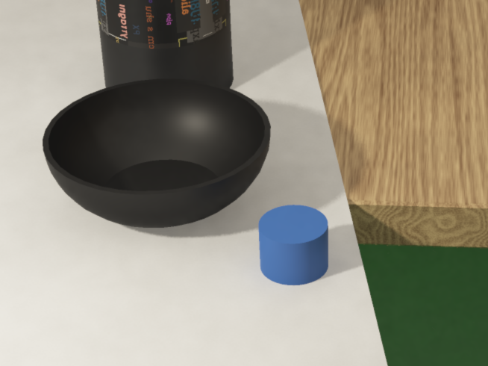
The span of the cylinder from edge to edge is 32 millimetres.
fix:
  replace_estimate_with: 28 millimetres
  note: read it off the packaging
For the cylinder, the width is 28 millimetres.
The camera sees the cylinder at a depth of 579 millimetres.
